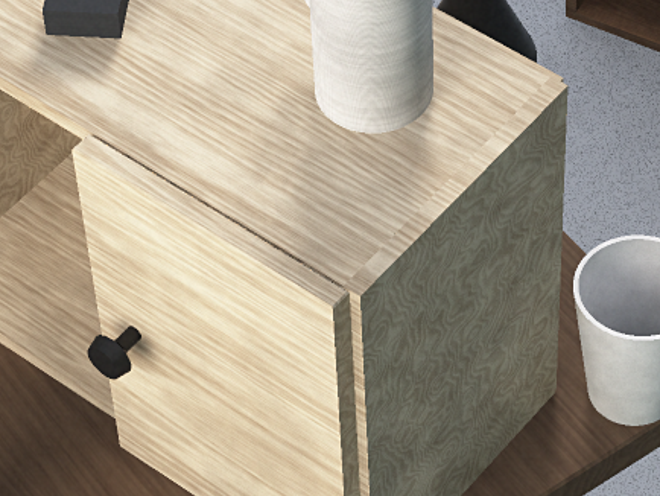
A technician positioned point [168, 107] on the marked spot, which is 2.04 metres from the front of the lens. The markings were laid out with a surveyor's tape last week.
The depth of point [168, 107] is 2.04 metres.
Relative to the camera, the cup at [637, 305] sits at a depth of 2.3 metres.
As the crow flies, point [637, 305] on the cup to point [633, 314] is 0.01 metres.
